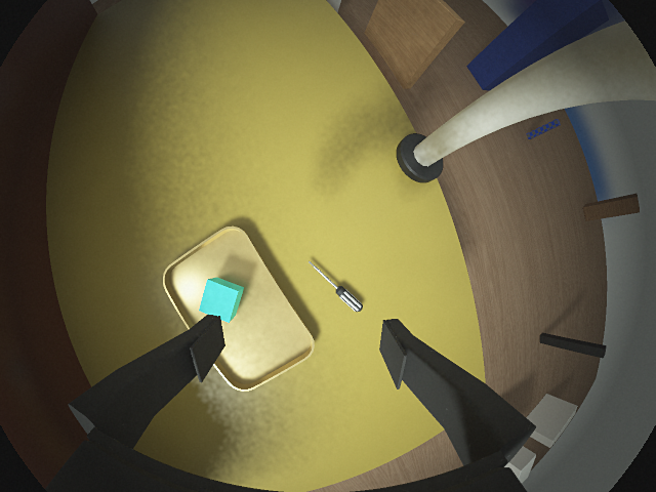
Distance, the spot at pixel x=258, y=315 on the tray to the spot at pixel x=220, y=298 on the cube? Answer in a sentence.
The 3D distance between the spot at pixel x=258, y=315 on the tray and the spot at pixel x=220, y=298 on the cube comes to 0.067m.
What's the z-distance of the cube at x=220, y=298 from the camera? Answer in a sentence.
The depth of the cube at x=220, y=298 is 0.259m.
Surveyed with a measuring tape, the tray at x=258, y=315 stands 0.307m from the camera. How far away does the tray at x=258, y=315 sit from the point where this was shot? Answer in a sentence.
Measured from the camera, the tray at x=258, y=315 is 0.307m away.
